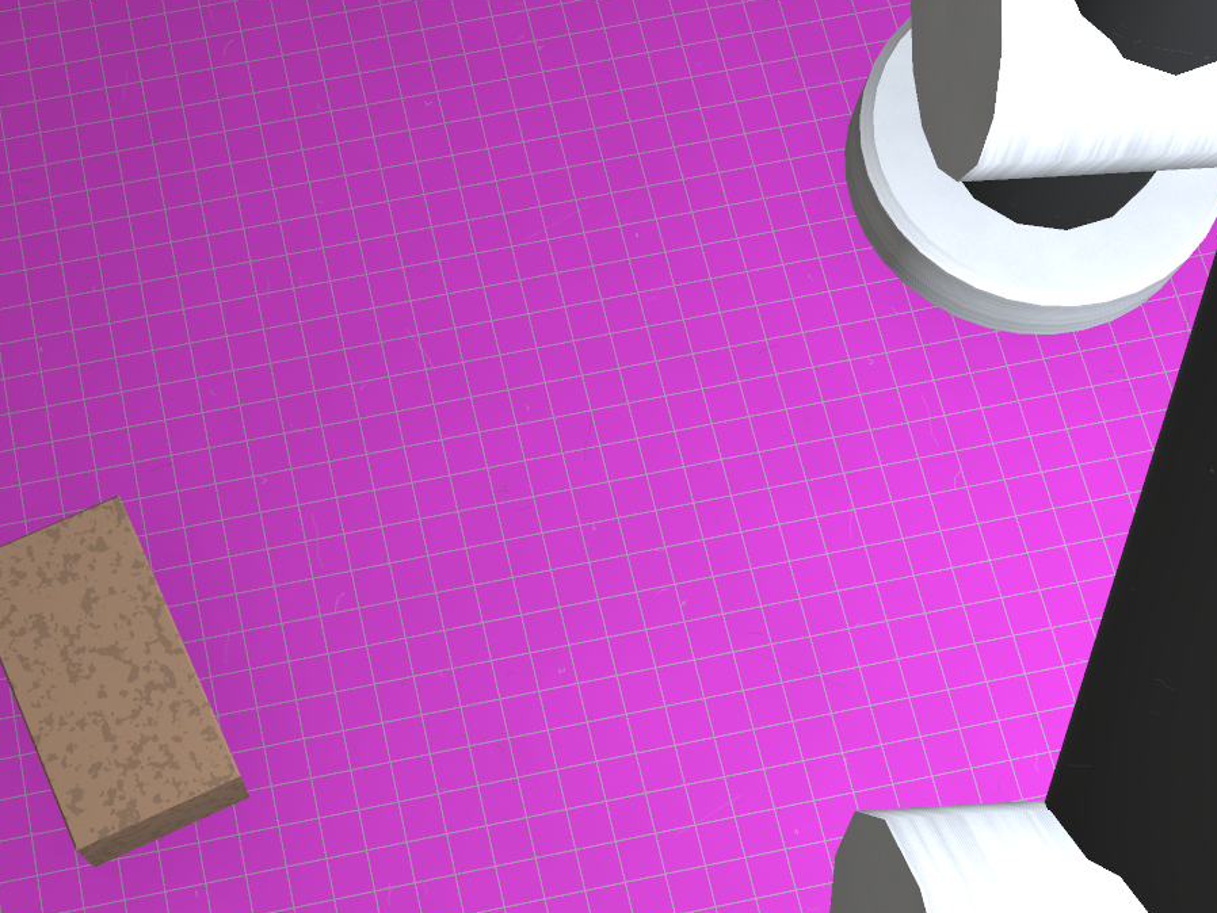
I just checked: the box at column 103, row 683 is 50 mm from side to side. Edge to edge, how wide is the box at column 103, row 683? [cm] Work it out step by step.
Actual size ≈ 5.0 cm (your figure)
So the width is 5.0 cm.
